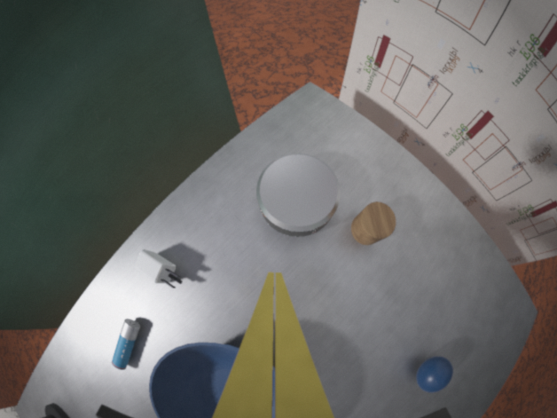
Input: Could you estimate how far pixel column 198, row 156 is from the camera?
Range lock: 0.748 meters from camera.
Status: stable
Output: 0.748 meters, going by the figure you gave.
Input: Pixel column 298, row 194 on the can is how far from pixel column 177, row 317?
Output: 0.208 meters
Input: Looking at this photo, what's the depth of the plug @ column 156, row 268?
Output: 0.221 meters from the camera.
